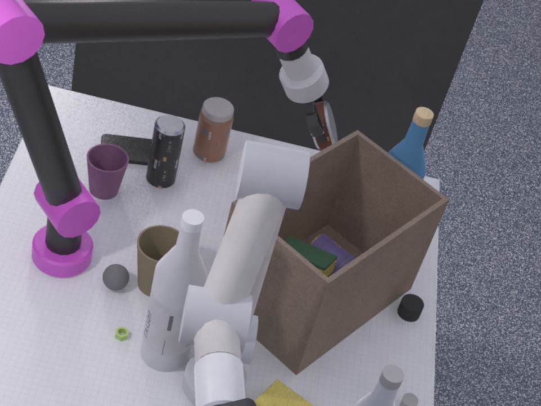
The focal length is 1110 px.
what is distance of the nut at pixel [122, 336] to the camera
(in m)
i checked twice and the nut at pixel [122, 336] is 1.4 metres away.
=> 1.4 metres
